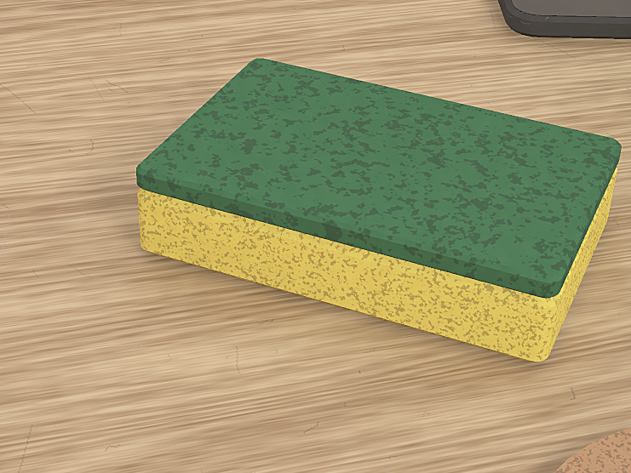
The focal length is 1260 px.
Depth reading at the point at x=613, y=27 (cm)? Looks like 43.4 cm.
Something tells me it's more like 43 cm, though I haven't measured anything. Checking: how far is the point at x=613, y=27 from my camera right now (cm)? Maybe 43.4 cm.
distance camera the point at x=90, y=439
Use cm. The point at x=90, y=439 sits about 26.7 cm away.
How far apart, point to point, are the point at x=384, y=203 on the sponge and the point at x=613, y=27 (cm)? Just about 17.3 cm.
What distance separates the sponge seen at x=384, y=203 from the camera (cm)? Roughly 29.9 cm from the viewpoint.
